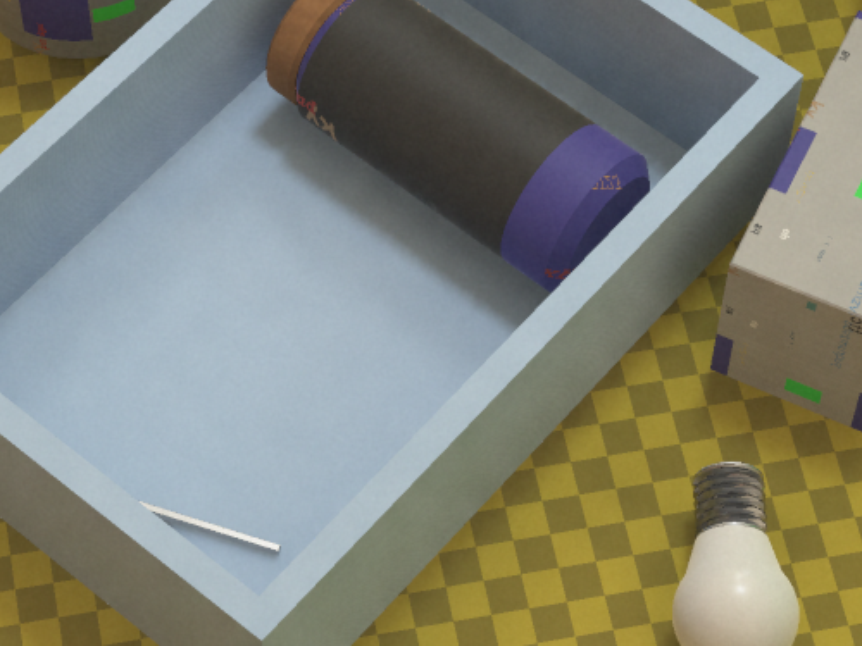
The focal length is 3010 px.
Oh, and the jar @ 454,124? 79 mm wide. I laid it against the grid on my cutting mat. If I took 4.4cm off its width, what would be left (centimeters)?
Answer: That comes to 3.5cm.
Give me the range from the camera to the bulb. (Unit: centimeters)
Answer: The camera is 136cm from the bulb.
